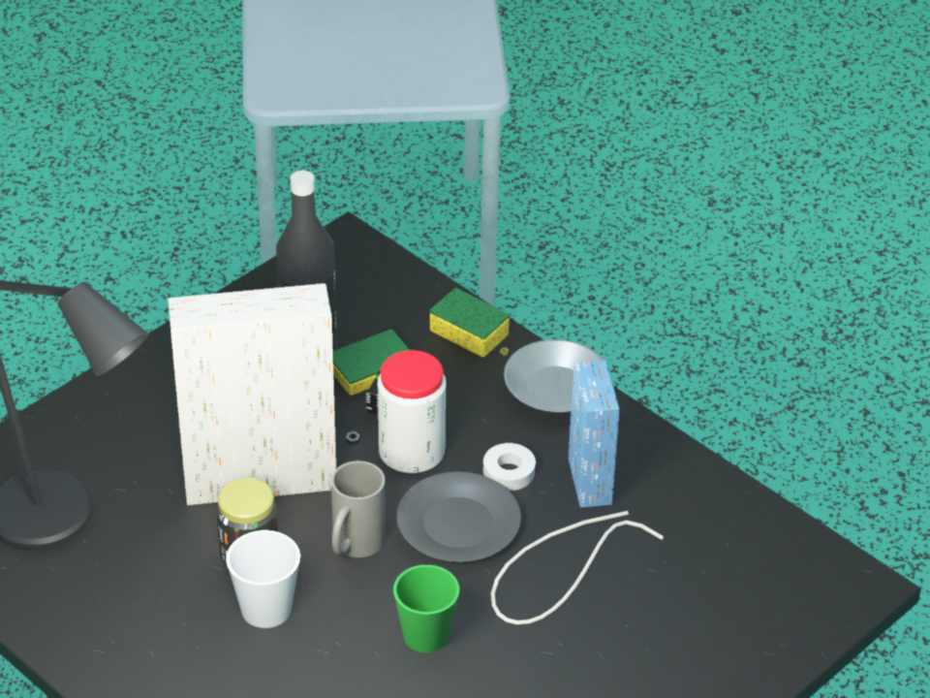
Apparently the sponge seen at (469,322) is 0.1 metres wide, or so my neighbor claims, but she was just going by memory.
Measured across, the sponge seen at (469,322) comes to 0.07 metres.
